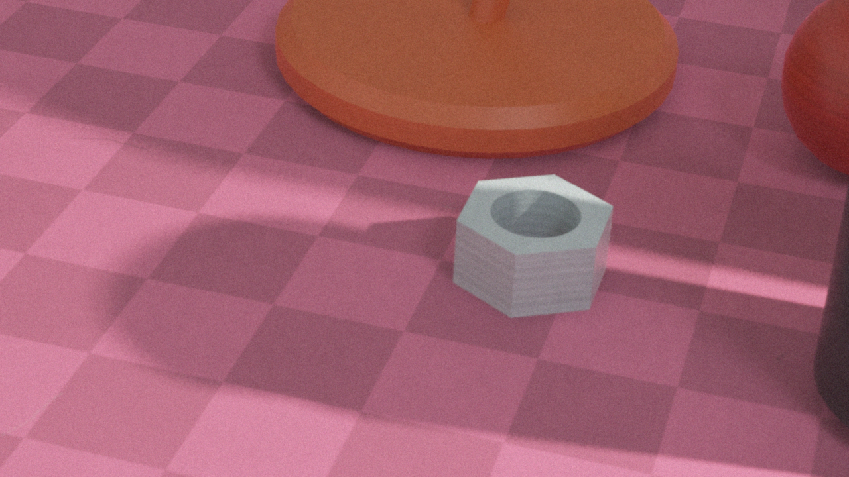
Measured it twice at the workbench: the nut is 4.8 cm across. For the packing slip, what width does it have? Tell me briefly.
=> 4.8 cm wide.
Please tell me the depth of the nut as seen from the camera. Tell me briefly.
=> The depth is 55.4 cm.
